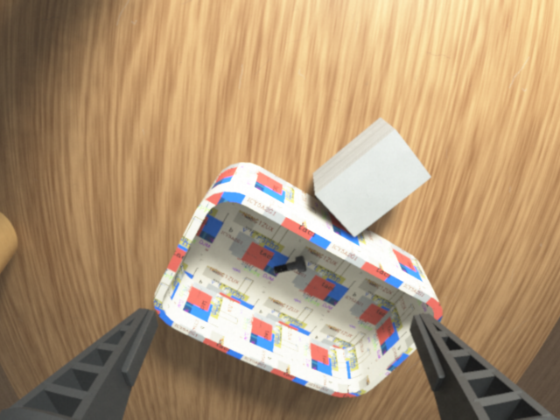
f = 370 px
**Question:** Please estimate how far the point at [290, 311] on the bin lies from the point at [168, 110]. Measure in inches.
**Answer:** roughly 8.9 inches

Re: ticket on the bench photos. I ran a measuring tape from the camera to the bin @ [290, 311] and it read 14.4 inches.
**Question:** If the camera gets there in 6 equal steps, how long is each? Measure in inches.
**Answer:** 2.4 inches

